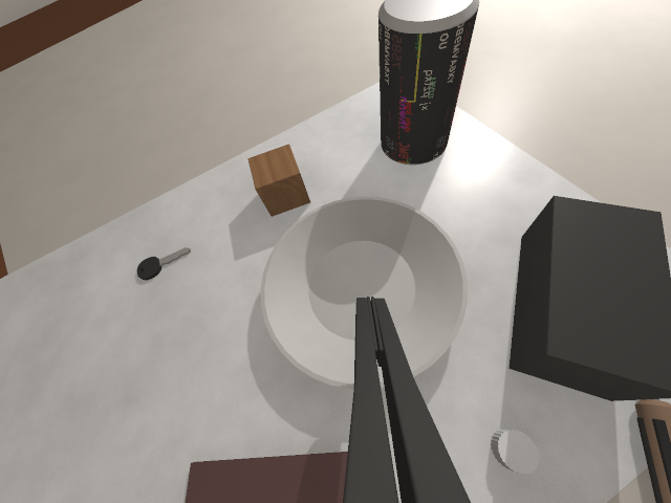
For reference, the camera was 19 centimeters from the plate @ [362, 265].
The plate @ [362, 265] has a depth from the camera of 19 centimeters.
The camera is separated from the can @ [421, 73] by 16 centimeters.
